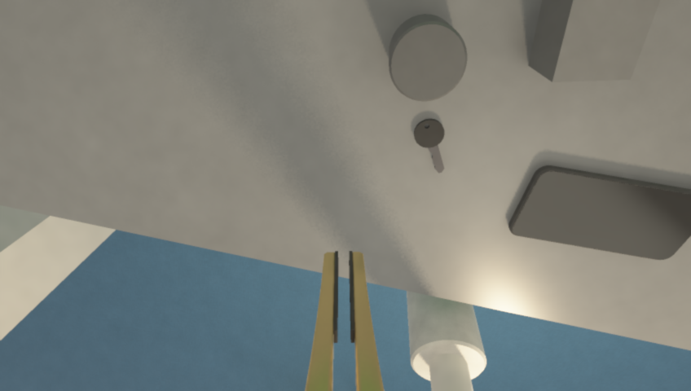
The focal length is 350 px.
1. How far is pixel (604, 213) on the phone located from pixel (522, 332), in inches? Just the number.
59.6
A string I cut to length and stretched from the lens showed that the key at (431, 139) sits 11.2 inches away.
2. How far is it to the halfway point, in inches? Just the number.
5.6
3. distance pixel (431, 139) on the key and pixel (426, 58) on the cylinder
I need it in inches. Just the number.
3.2
